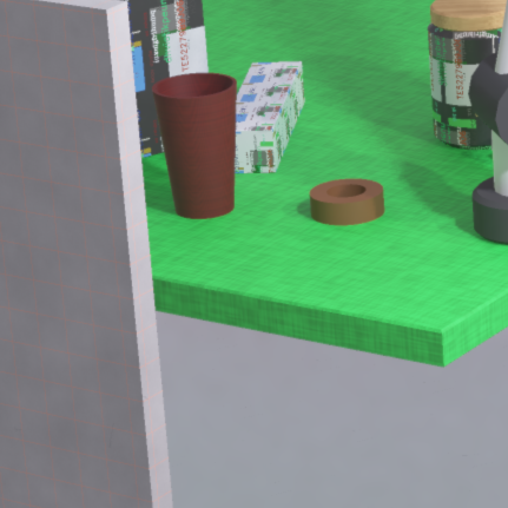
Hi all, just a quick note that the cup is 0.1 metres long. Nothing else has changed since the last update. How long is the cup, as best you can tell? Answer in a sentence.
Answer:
The stated value is 0.1 metres.
